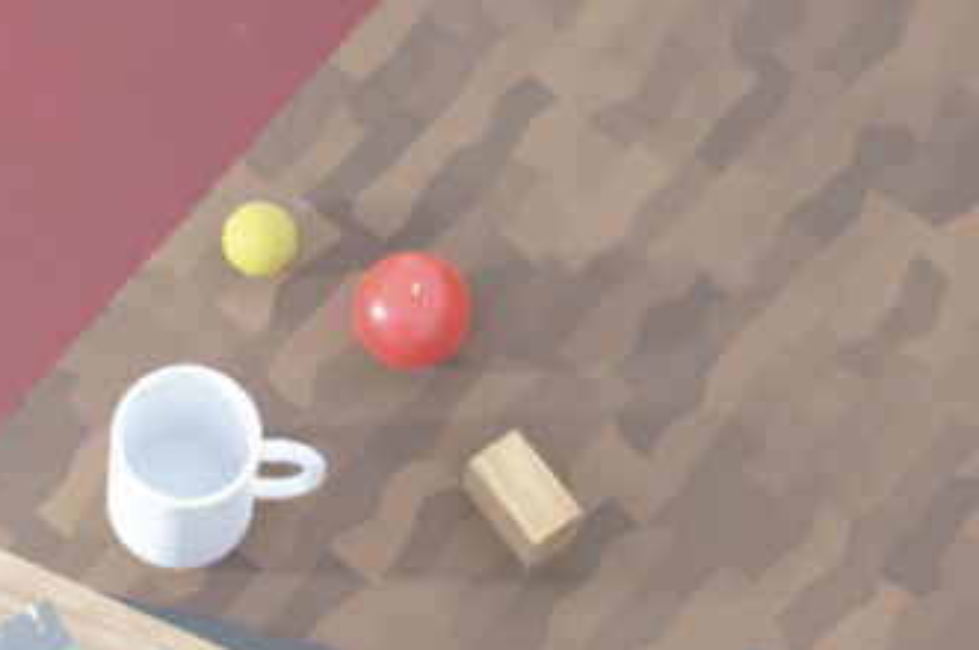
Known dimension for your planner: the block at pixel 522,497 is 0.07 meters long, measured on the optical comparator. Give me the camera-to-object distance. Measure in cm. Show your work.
Real size: about 7.0 cm (from the question)
Edge pixels: (486, 452), (558, 545)
Apparent size = sqrt((558 - 486)^2 + (545 - 452)^2) = 118 px
Focal length: about 6630 px
Distance = focal length * real size / apparent size = 6630 * 7.0 / 118 = 393.3 cm
